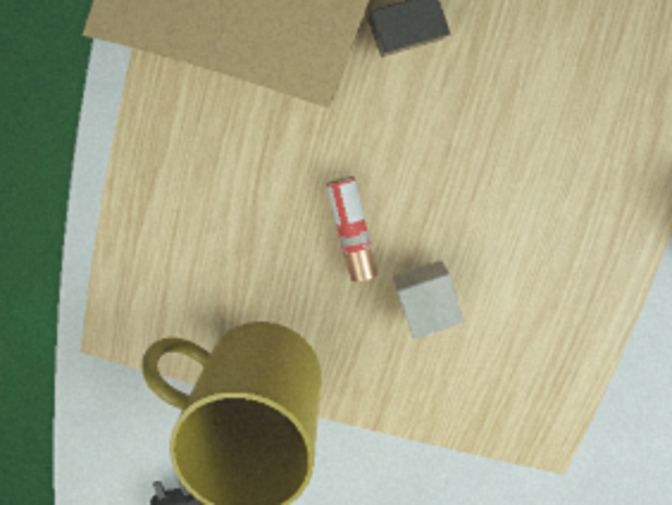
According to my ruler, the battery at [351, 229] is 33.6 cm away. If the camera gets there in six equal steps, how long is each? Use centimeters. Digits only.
5.6
